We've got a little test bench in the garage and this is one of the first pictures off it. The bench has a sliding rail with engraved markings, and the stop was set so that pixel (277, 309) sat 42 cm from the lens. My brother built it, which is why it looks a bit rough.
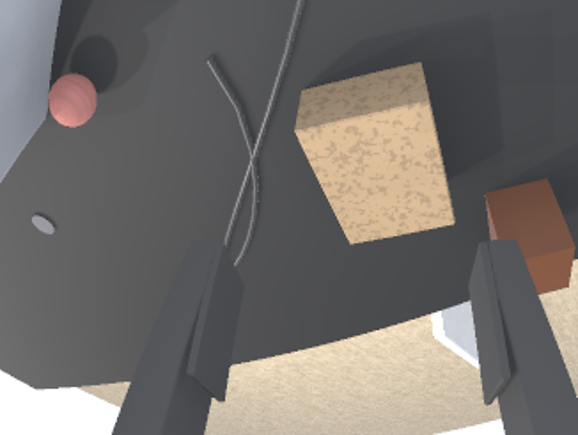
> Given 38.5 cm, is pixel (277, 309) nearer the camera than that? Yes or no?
no
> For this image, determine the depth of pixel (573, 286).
220 cm
